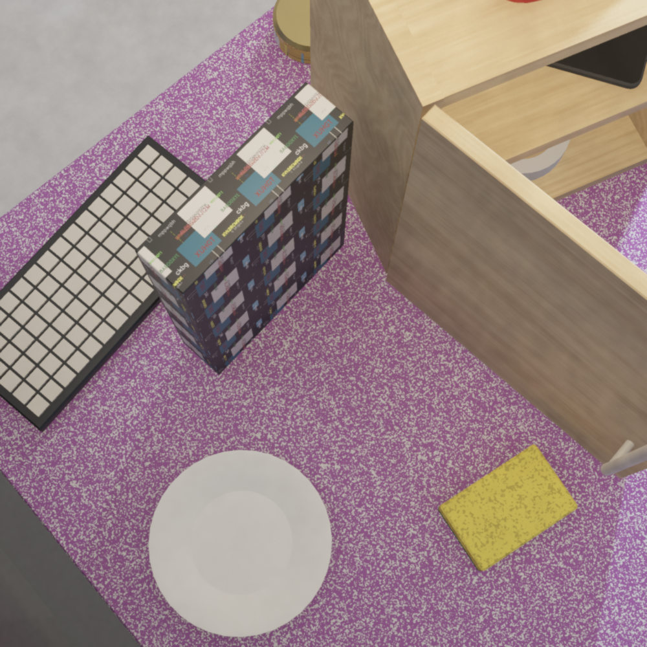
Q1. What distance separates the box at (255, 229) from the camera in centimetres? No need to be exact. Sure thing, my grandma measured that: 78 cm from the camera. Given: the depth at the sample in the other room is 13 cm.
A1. 78 cm

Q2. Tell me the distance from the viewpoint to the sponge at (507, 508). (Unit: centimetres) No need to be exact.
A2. approximately 97 cm

